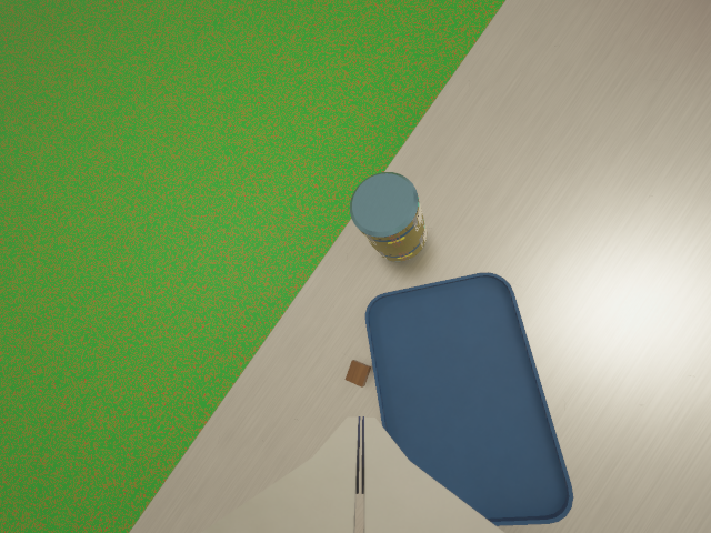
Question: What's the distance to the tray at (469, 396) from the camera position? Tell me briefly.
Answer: It's about 377 mm away.

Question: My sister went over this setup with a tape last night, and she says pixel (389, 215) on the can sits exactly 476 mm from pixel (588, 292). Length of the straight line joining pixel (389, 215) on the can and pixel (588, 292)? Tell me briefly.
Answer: You said it's 476 mm.

